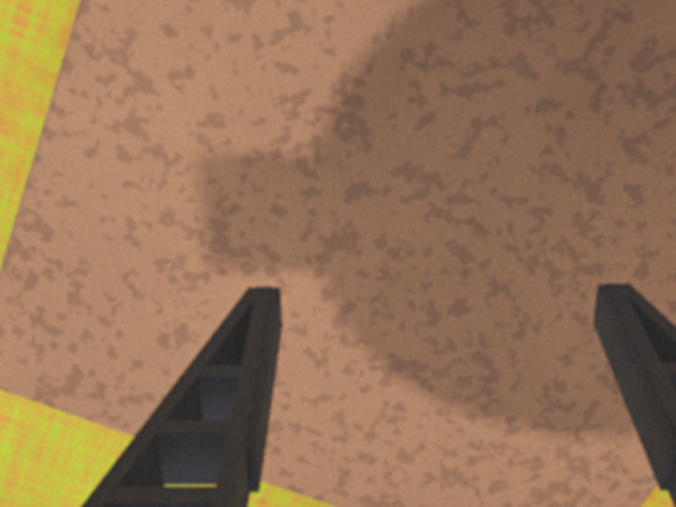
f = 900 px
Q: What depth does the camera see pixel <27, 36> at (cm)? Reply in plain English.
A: 16.8 centimetres or so.
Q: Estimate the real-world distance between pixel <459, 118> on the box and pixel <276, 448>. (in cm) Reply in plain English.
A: The distance is about 7.7 centimetres.
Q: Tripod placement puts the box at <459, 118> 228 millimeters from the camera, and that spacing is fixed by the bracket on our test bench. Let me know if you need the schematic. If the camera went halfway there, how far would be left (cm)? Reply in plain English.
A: That comes to 11.4 centimetres.
